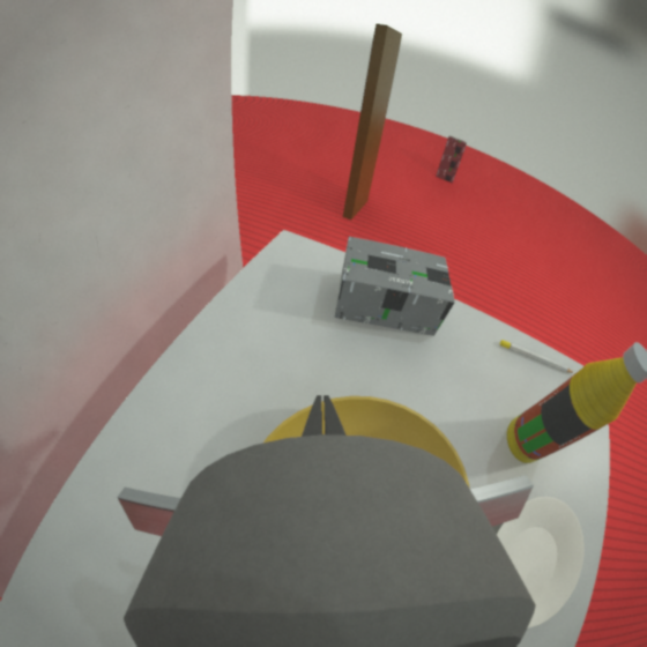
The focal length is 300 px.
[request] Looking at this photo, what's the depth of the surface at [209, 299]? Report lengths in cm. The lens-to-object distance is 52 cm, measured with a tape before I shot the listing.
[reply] 52 cm
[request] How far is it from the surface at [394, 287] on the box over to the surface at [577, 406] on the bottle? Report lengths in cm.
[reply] around 21.3 cm
